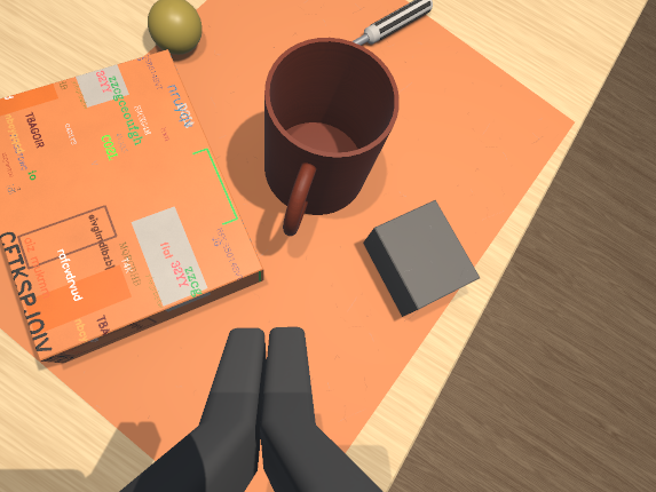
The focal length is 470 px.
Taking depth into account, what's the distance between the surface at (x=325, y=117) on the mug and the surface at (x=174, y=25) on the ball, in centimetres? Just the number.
13.6
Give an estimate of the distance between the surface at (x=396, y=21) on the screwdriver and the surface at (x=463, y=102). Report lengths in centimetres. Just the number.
9.3
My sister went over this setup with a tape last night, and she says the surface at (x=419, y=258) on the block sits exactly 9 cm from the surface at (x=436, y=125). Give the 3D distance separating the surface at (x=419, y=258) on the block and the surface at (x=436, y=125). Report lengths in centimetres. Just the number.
9
